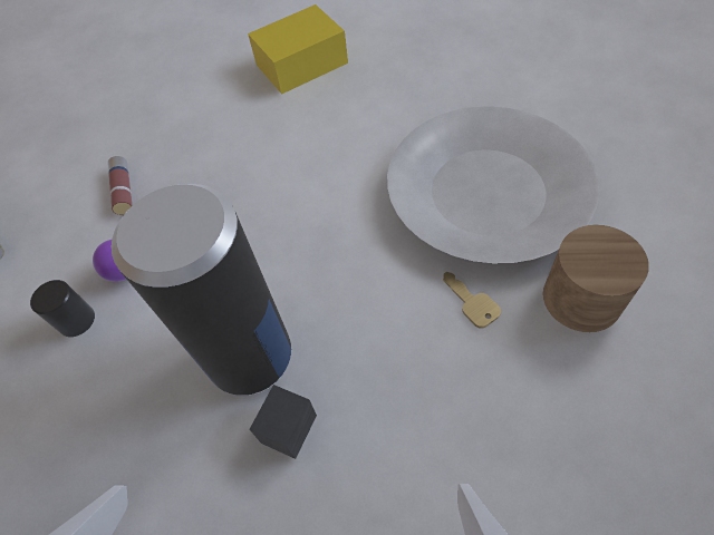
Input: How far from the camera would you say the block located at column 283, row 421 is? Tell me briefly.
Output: Somewhere near 28.6 cm.
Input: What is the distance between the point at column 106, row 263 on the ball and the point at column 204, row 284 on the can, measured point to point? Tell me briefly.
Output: Around 16.7 cm.
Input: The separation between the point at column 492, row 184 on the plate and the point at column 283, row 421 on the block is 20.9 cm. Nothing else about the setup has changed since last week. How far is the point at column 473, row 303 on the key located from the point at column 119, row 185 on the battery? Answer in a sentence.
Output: It comes to 25.6 cm.
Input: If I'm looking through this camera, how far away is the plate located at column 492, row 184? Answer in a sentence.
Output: The depth is 36.9 cm.
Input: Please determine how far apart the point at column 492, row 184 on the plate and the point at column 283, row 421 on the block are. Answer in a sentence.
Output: I get 20.9 cm.
